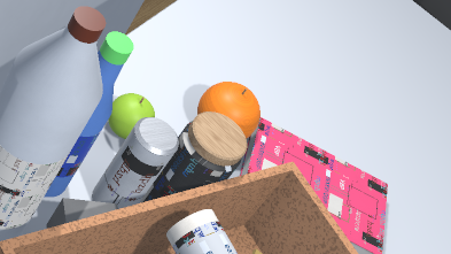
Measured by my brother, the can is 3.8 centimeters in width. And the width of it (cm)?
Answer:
3.8 centimeters
